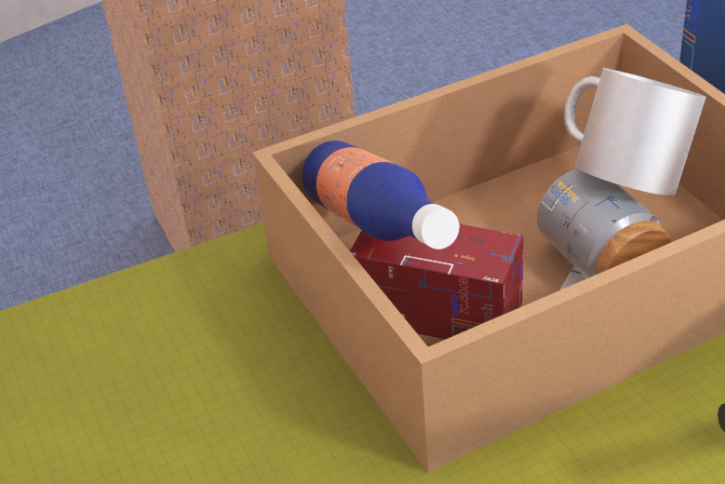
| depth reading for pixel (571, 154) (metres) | 1.23 |
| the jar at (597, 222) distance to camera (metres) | 1.03 |
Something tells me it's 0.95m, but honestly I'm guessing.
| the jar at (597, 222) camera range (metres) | 1.03 |
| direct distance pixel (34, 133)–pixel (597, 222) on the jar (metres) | 2.23 |
